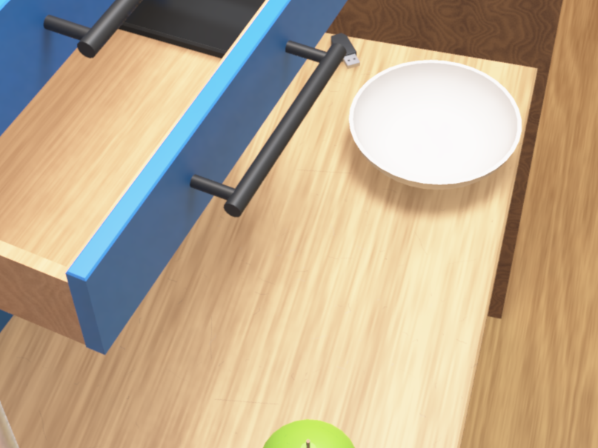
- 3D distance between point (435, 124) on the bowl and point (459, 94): 34 mm
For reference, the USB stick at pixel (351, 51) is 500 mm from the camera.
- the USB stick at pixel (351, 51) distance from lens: 500 mm
